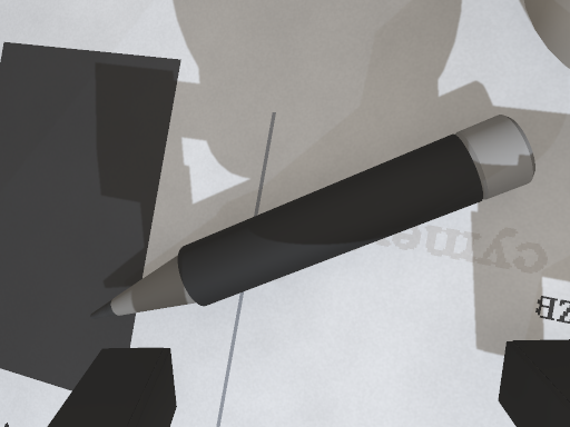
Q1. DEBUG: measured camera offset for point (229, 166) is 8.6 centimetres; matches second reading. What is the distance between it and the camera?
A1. 8.6 centimetres.

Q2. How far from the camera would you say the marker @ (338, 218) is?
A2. 6.9 centimetres.

